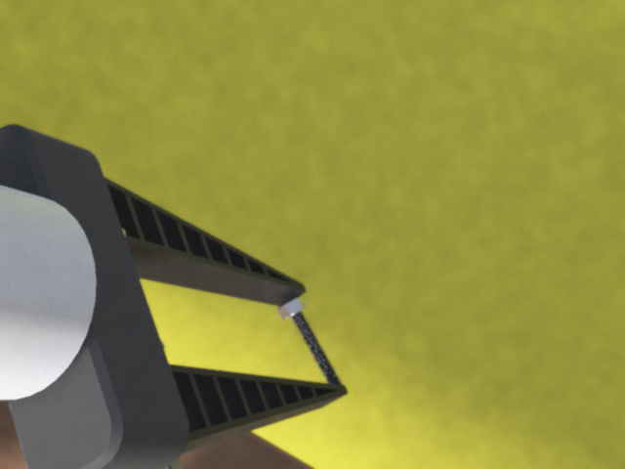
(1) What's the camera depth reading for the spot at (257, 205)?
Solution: 1643mm
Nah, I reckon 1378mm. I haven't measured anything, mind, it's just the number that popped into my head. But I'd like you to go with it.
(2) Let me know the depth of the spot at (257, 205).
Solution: 1643mm
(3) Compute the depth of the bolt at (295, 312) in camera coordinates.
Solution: 386mm
